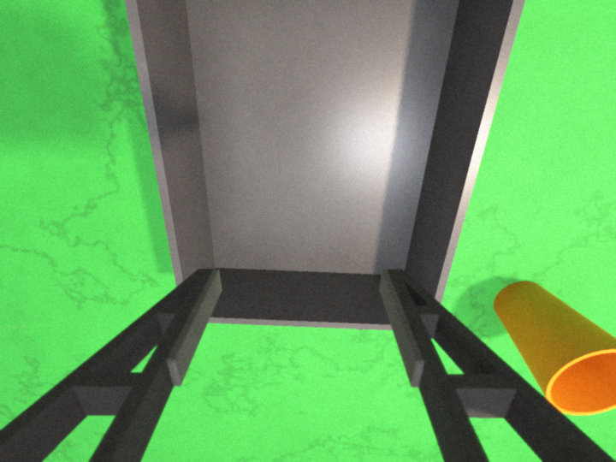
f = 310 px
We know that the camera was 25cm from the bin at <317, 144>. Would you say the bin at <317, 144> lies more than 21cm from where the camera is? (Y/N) Y
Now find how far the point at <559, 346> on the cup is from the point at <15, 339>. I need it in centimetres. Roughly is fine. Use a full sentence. A straight line from the point at <559, 346> on the cup to the point at <15, 339> would be 54cm long.
